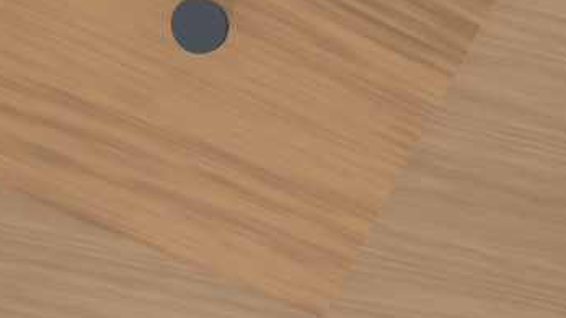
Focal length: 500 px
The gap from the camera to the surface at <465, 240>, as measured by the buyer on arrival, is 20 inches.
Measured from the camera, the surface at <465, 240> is 20 inches away.
